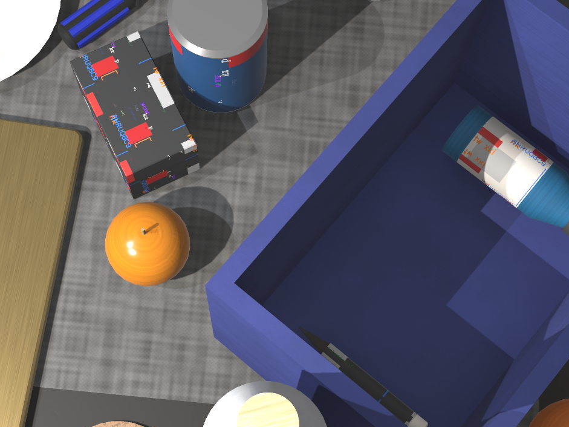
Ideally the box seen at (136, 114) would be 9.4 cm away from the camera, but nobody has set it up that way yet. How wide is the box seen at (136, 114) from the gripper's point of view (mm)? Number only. 60
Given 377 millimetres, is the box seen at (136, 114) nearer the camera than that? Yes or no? no
